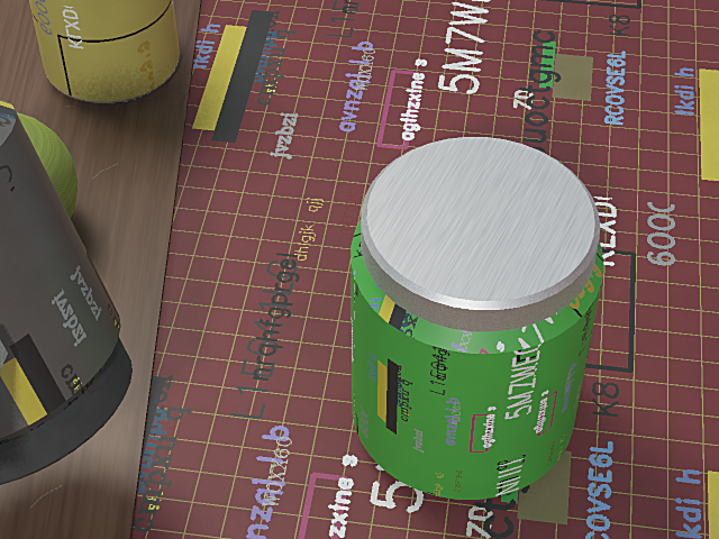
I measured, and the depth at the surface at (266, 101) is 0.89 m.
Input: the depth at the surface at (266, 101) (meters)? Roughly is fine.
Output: 0.89 m.
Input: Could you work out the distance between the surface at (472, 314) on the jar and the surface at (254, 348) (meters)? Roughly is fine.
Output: 0.2 m.
